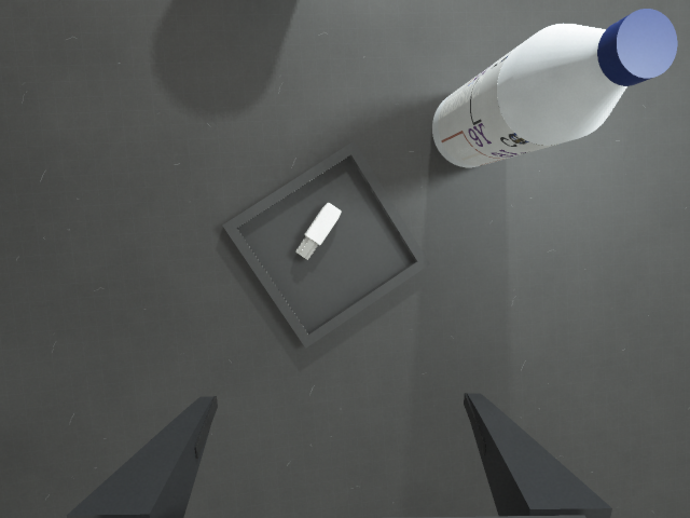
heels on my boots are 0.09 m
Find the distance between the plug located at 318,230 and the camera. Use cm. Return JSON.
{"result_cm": 39}
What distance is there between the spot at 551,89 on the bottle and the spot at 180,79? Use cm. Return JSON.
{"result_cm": 26.9}
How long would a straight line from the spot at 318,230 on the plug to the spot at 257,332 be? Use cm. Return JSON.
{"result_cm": 9.8}
